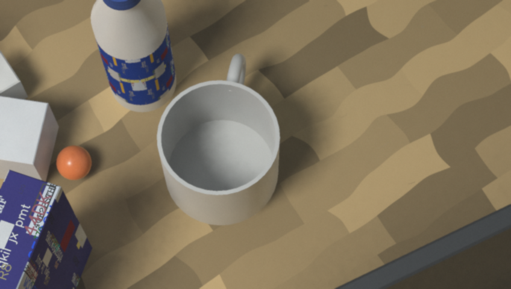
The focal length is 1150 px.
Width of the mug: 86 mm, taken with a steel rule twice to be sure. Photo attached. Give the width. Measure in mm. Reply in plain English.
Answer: It's 86 mm.
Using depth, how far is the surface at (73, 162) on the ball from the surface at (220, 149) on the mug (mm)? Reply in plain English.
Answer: It comes to 107 mm.
